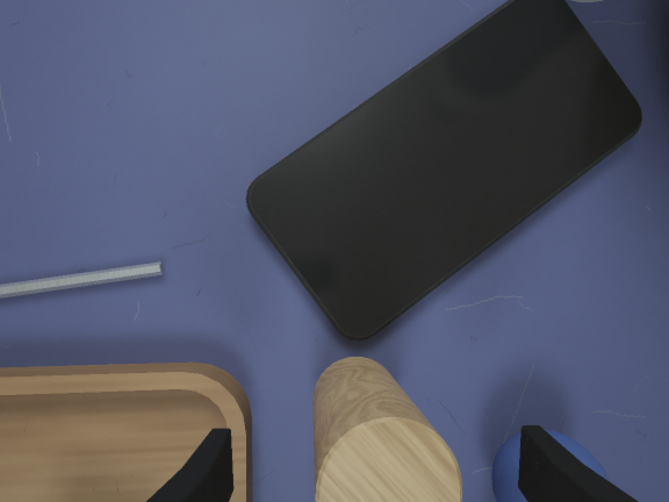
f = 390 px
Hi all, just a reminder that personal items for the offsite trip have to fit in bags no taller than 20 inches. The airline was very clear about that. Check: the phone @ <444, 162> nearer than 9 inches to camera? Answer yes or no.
Yes

